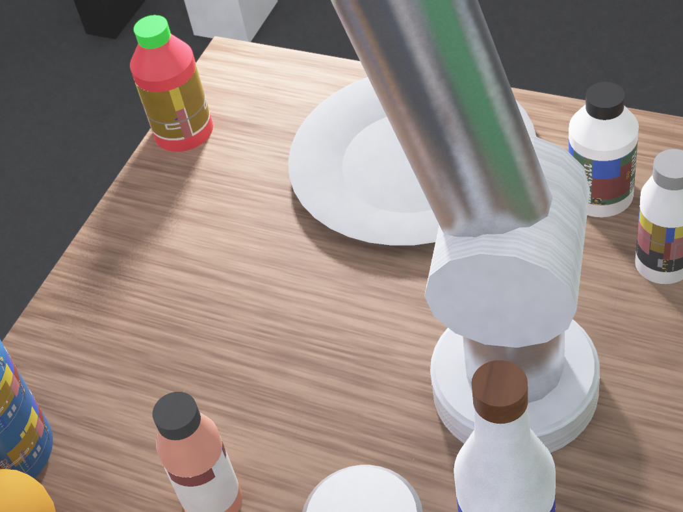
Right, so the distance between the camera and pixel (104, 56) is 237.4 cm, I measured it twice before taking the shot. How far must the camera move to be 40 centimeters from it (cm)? 197.4
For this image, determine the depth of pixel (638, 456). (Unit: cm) 75.4
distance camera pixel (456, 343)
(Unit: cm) 79
